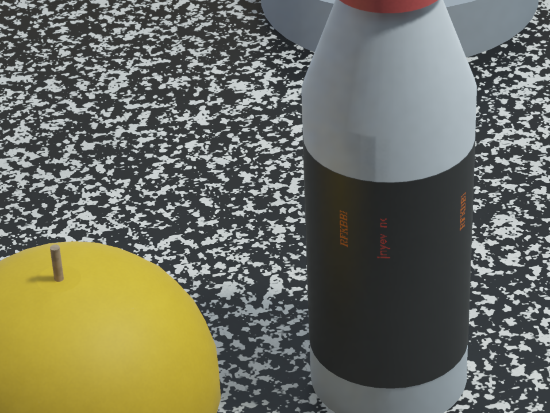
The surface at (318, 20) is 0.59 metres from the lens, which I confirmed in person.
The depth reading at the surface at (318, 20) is 0.59 metres.
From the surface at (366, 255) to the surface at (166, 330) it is 0.053 metres.
